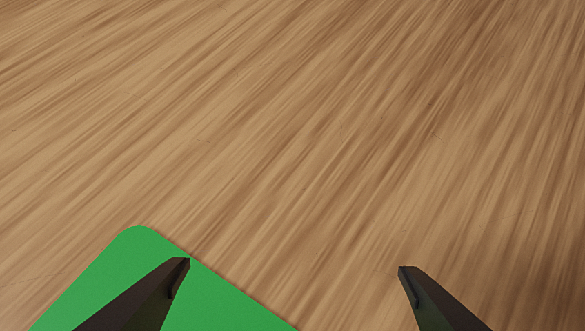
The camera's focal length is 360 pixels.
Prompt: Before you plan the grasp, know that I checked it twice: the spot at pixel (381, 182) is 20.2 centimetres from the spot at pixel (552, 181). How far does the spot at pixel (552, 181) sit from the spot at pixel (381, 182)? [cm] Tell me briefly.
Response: Based on your figure, 20.2 centimetres.

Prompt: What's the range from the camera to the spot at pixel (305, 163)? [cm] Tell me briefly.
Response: 37.7 centimetres.

